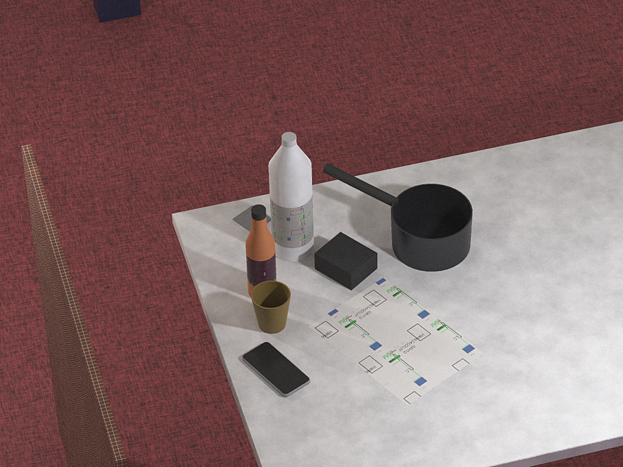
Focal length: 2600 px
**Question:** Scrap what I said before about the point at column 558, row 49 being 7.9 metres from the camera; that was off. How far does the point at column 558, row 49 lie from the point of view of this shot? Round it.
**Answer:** 6.9 metres

